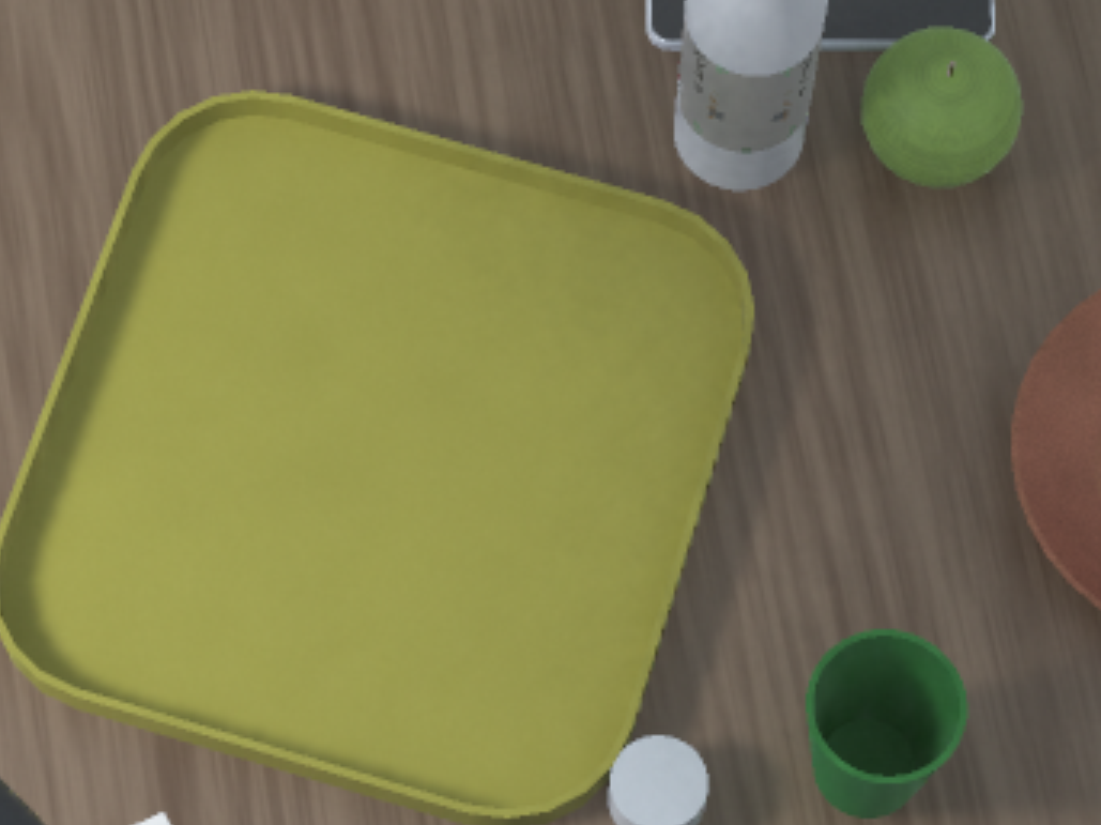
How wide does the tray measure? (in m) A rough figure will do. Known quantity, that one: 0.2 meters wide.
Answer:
0.2 meters
